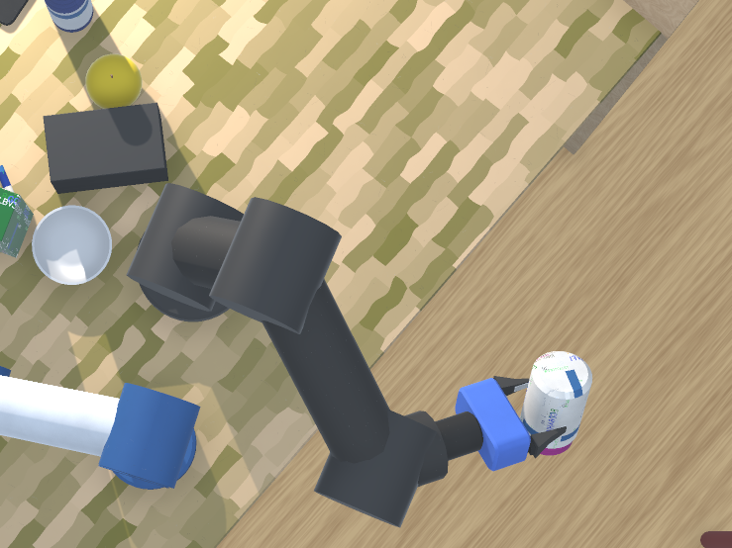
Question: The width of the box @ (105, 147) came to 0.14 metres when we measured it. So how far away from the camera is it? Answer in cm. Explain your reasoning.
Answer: Physical size = 14.0 cm (from the question)
Endpoints: (48, 155), (163, 141)
Size in the image = √((163 - 48)² + (155 - 141)²) = 116 px
Focal length ≈ 2290 px
Distance = focal length × physical size / size in the image = 2290 × 14.0 / 116 = 276.4 cm
